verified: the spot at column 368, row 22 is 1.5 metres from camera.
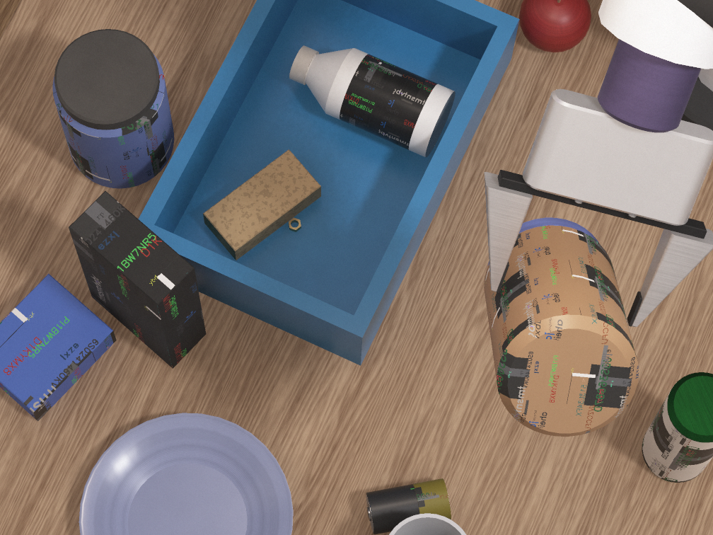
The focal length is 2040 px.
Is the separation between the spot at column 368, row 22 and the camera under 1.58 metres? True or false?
true
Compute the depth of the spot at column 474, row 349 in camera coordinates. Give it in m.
1.42 metres
